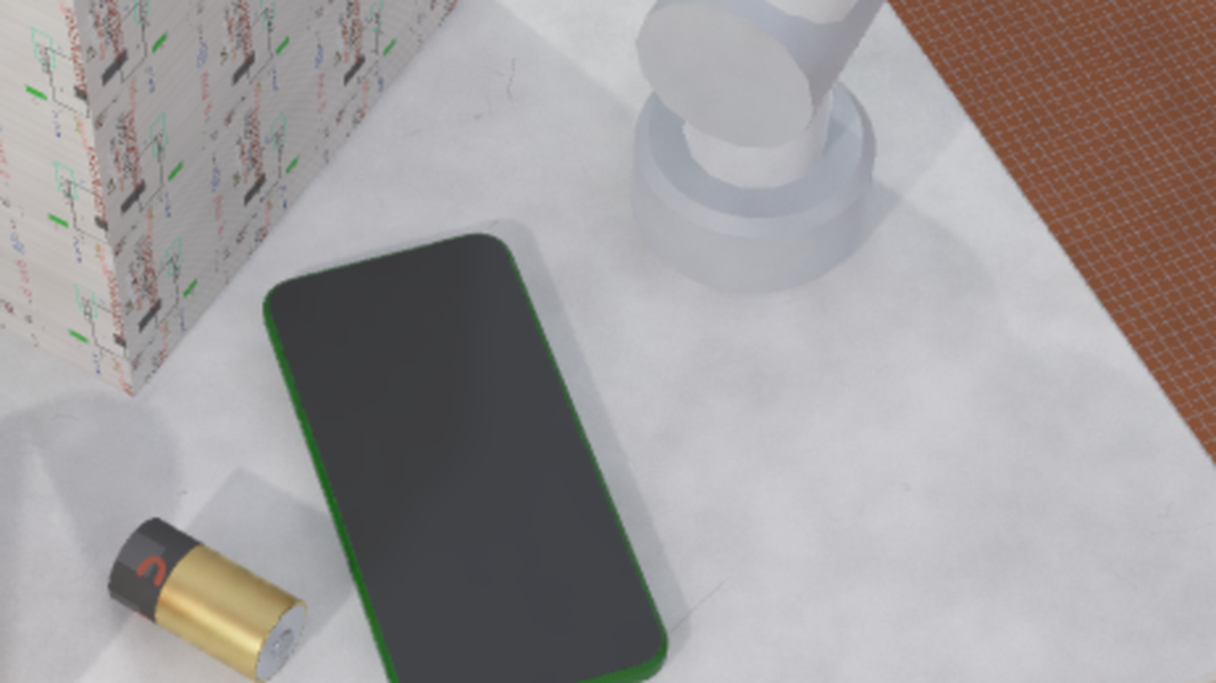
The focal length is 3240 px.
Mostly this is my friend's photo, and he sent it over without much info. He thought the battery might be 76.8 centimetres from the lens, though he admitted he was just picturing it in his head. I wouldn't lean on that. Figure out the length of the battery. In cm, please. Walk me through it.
Distance from the camera ≈ 88.8 cm
Edges: (121, 549), (293, 650)
Apparent span = √((293 − 121)² + (650 − 549)²) = 199 px
True span = distance from the camera × apparent span / focal length = 88.8 × 199 / 3240 = 5.5 cm
